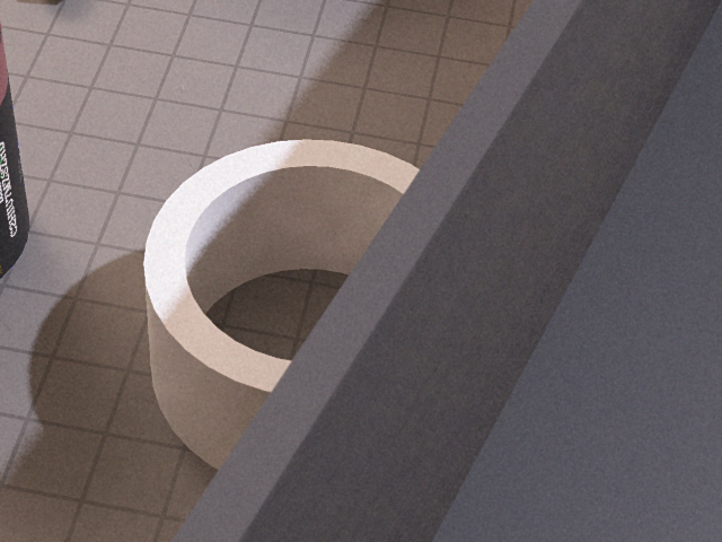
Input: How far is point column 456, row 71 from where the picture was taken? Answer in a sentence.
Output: I'd say 57.8 centimetres.
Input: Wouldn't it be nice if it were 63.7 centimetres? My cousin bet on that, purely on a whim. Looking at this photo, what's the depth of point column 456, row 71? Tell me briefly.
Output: Depth: 57.8 centimetres.
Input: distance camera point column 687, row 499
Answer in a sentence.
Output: I'd say 45.6 centimetres.
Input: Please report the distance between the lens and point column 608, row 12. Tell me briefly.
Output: Estimated at 37.9 centimetres.
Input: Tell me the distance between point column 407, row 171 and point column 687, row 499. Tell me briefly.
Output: Looks like 12.9 centimetres.
